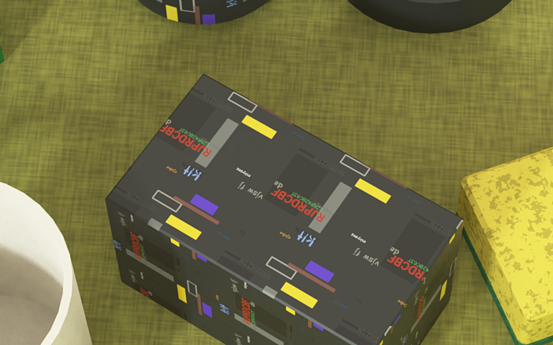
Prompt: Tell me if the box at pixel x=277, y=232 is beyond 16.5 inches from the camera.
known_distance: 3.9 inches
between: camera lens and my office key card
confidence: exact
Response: yes

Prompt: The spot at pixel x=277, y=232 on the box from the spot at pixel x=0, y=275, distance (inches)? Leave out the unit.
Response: 4.8

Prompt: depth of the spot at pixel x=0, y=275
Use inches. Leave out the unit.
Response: 28.4

